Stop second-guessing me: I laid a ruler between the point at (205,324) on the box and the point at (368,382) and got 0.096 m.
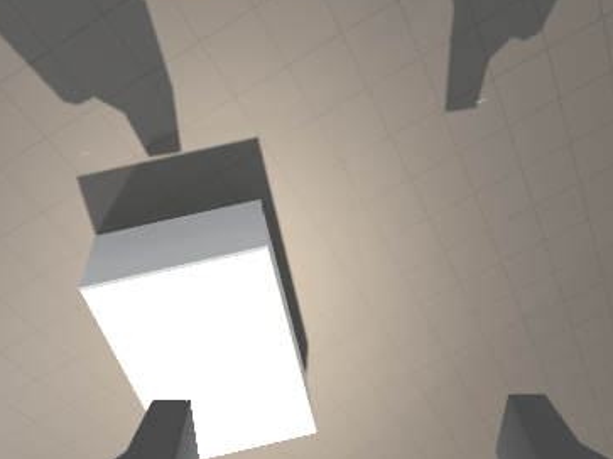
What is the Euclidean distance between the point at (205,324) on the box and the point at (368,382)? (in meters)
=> 0.096 m
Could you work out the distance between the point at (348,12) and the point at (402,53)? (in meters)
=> 0.02 m
